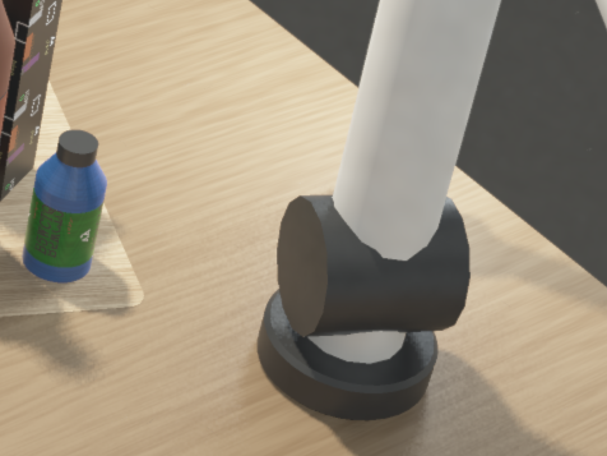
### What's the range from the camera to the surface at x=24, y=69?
1.62 meters

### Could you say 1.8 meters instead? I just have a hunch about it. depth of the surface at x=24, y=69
1.62 meters

